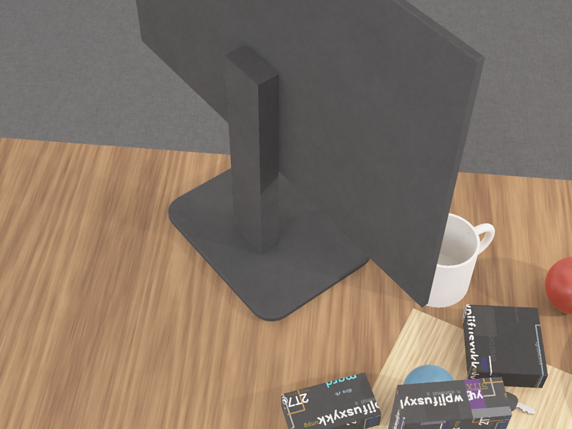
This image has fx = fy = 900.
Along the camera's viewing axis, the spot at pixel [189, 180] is 115.3 cm out.
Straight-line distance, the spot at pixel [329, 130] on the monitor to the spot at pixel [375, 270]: 27.2 cm.
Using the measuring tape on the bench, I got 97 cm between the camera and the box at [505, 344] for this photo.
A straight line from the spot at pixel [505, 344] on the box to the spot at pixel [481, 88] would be 158.2 cm long.
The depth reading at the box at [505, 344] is 97 cm.
